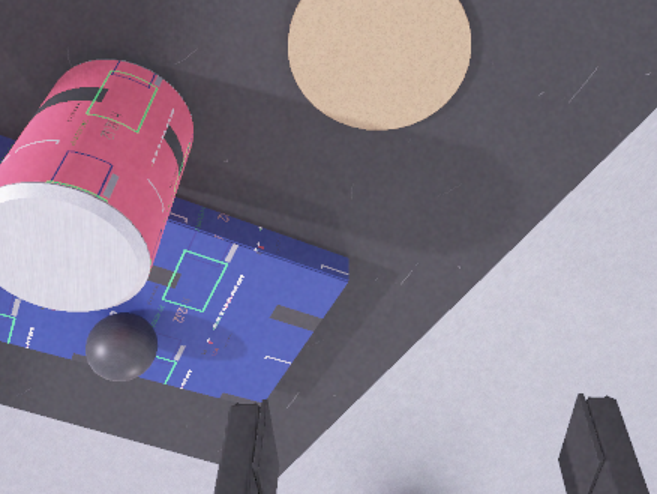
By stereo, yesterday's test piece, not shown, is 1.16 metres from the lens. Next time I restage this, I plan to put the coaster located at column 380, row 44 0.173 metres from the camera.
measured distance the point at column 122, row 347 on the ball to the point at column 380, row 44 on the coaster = 0.236 metres
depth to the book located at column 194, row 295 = 0.433 metres
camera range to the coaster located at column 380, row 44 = 0.328 metres
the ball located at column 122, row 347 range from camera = 0.415 metres
